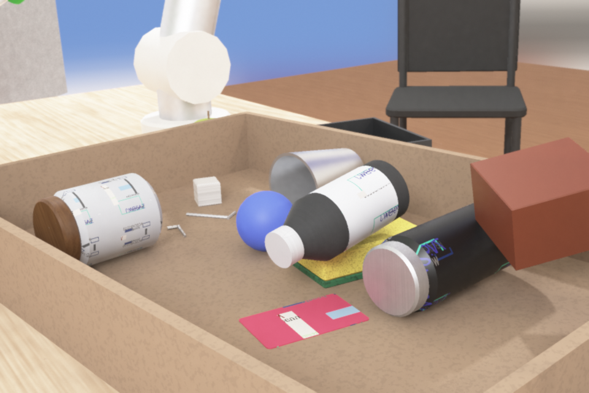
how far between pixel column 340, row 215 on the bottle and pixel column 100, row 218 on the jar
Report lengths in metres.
roughly 0.22 m
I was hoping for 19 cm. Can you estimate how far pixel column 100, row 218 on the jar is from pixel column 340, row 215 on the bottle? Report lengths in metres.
roughly 0.22 m
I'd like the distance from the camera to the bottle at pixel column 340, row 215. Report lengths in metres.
roughly 0.593 m
